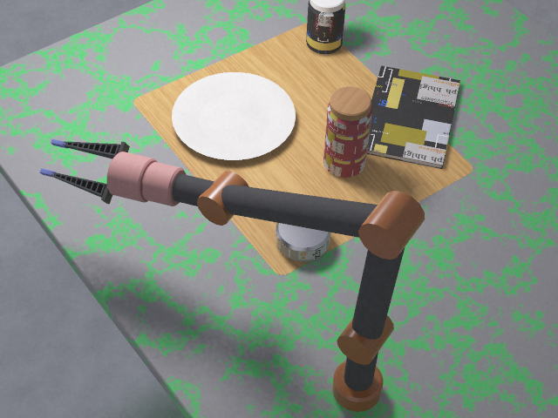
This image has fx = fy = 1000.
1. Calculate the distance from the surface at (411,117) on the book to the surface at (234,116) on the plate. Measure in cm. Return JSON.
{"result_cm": 31}
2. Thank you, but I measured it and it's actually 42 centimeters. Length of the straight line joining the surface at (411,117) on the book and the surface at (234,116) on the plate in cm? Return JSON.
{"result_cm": 42}
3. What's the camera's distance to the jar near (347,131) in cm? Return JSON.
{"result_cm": 214}
